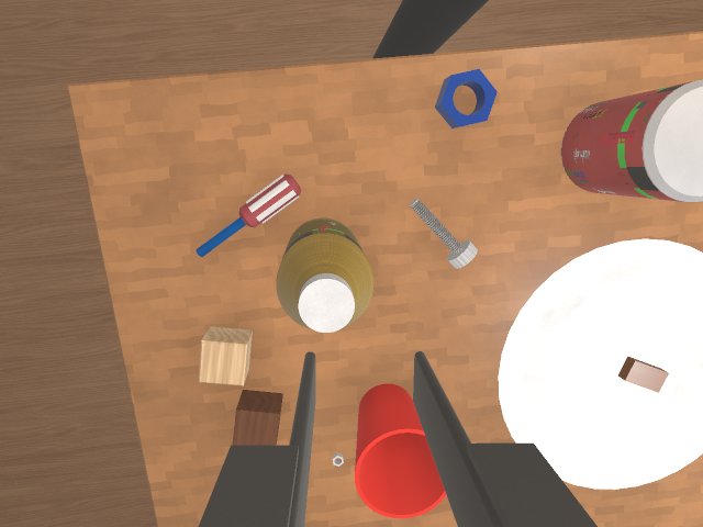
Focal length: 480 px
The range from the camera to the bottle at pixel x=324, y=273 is 262 mm.
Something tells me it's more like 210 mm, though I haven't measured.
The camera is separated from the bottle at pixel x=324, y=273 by 262 mm.
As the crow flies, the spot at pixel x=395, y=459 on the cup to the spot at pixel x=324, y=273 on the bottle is 220 mm.
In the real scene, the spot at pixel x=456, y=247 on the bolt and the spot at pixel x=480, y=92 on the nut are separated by 122 mm, point to point.
